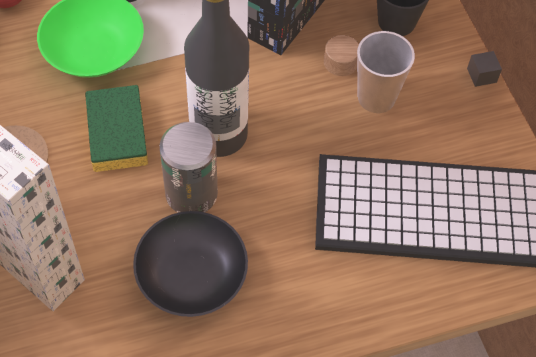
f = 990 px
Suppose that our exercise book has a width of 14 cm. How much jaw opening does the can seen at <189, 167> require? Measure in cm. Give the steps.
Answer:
Depth ≈ 115.3 cm
Edges: (162, 168), (216, 166)
Size in pixels = sqrt((216 - 162)^2 + (168 - 166)^2) = 54 px
Actual size = depth * size in pixels / focal length = 115.3 * 54 / 990 = 6.3 cm
